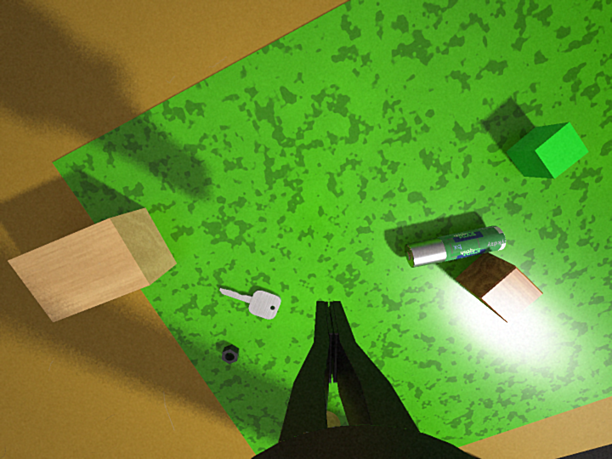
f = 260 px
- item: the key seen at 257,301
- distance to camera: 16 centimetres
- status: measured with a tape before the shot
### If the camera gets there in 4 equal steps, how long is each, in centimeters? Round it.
4

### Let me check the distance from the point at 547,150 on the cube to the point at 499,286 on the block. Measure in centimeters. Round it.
7

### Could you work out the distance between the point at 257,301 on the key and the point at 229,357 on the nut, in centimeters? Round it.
5

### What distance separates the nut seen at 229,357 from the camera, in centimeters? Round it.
17

